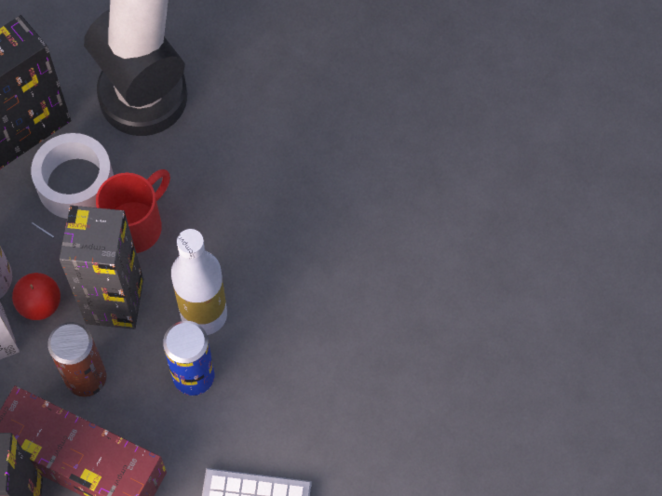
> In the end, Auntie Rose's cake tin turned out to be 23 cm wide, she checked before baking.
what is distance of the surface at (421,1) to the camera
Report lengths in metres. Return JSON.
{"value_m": 2.06}
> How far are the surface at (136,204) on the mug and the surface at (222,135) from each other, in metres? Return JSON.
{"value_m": 0.15}
